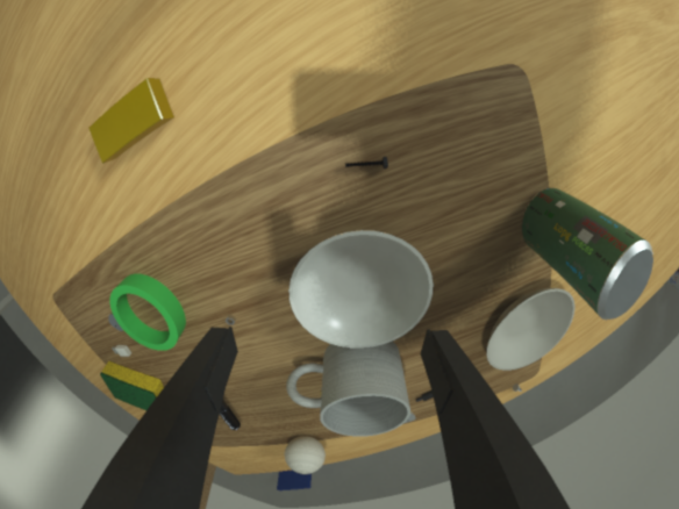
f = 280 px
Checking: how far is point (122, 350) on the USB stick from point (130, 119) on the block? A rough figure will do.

about 33 cm

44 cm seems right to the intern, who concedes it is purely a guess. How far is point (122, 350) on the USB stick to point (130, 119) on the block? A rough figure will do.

about 33 cm

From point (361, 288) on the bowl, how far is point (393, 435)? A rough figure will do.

about 33 cm

